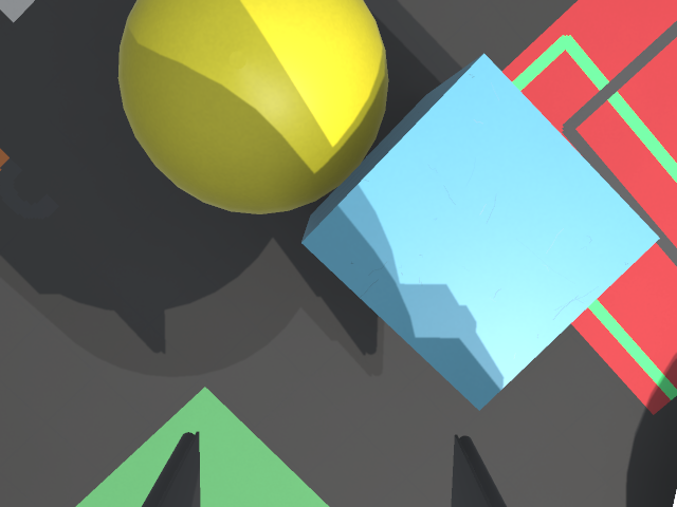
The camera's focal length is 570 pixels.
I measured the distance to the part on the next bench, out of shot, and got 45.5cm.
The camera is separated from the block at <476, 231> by 10.1cm.
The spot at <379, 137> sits 15.6cm from the camera.
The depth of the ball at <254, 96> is 9.9cm.
